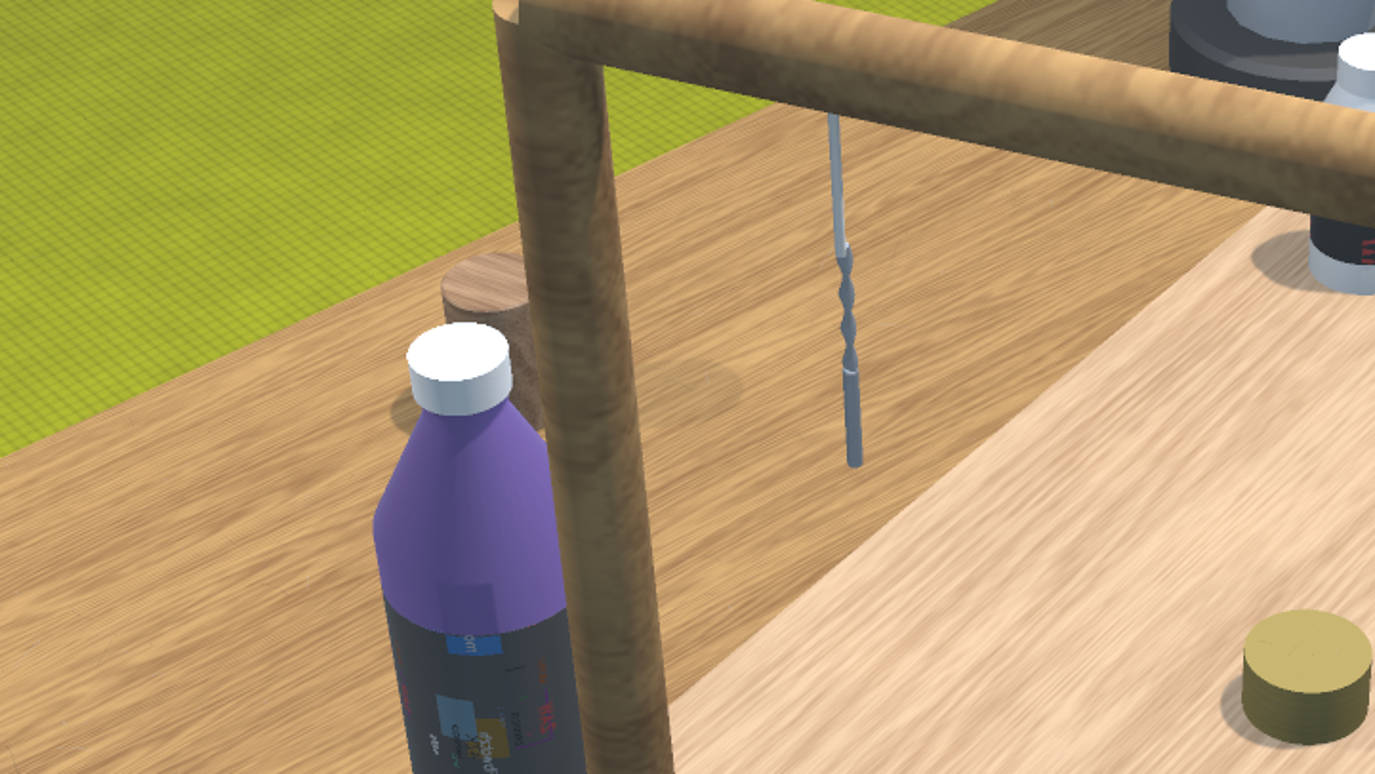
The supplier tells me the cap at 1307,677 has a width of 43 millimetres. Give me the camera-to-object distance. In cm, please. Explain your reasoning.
Physical size = 4.3 cm (as stated)
Endpoints: (1244, 674), (1370, 681)
Size in pixels = √((1370 - 1244)² + (681 - 674)²) = 126 px
Focal length ≈ 3250 px
Distance from the camera = focal length × physical size / size in pixels = 3250 × 4.3 / 126 = 110.9 cm
